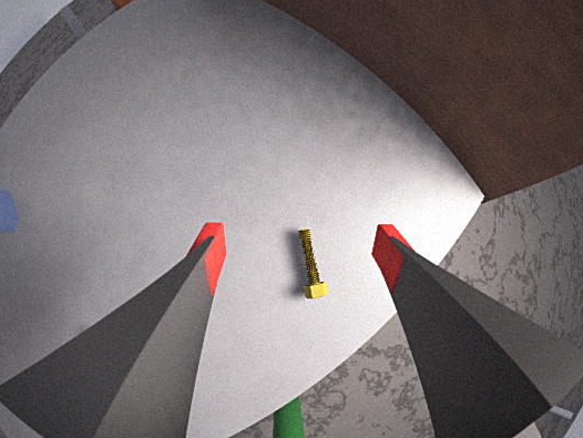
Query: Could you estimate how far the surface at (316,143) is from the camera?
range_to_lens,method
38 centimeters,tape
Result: 38 centimeters
